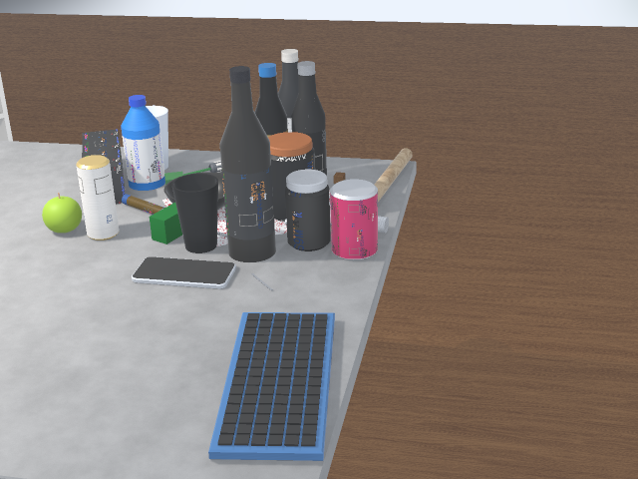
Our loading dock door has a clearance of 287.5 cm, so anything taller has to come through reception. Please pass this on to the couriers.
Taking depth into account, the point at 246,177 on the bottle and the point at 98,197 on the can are 27.3 cm apart.
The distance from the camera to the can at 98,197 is 156.6 cm.
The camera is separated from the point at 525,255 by 326.8 cm.
